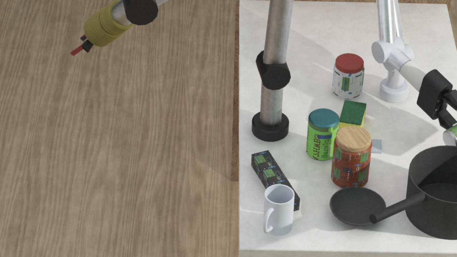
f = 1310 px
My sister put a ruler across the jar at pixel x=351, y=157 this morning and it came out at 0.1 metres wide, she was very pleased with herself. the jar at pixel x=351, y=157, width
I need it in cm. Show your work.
Physical span ≈ 10.0 cm, as given
No estimate is needed, so the answer is 10.0 cm.
